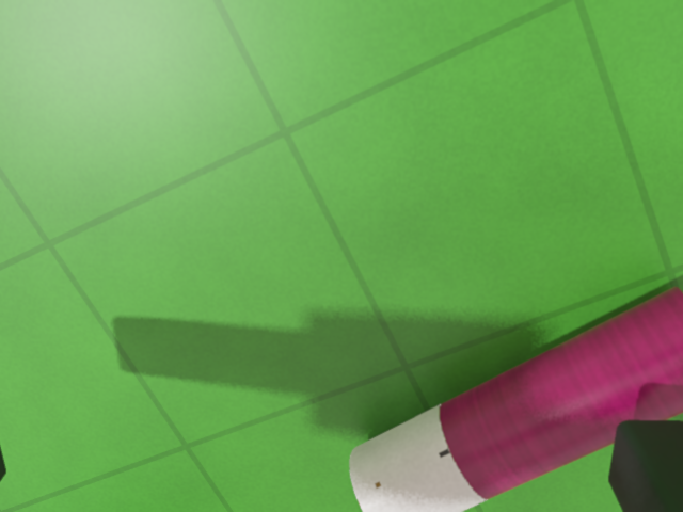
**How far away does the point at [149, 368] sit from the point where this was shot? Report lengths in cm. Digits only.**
13.3

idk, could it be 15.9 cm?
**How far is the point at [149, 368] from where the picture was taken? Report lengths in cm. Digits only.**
13.3

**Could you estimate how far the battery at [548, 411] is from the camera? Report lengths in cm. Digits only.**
10.9

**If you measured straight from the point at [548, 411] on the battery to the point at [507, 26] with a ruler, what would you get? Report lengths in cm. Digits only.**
6.1

